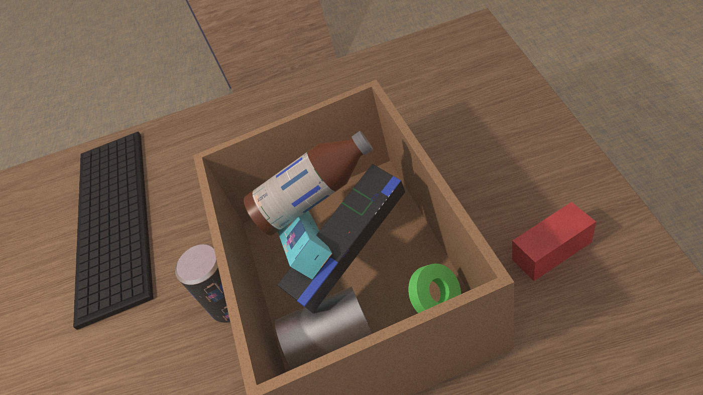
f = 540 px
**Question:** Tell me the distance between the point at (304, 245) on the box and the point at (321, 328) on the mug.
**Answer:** roughly 10.8 cm

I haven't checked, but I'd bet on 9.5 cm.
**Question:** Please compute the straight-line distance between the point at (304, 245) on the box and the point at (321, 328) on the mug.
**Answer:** roughly 10.8 cm

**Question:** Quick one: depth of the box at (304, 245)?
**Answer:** roughly 64.7 cm

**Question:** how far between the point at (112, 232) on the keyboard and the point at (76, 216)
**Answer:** roughly 12.9 cm

